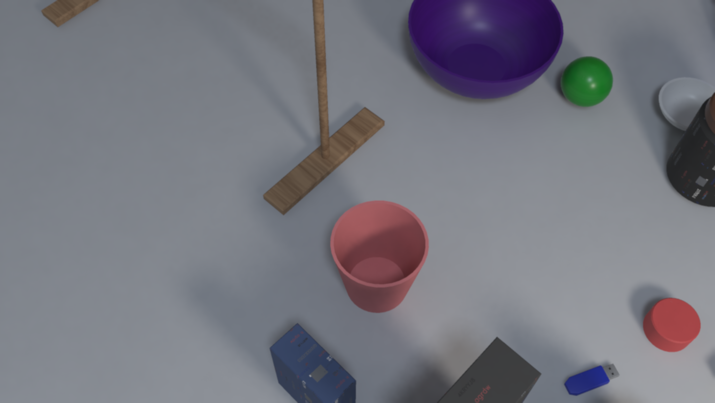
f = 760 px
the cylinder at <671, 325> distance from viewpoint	0.709 m
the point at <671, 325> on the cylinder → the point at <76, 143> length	0.646 m
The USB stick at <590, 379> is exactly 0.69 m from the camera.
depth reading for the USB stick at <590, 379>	0.69 m
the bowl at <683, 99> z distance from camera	0.864 m
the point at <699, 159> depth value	0.746 m
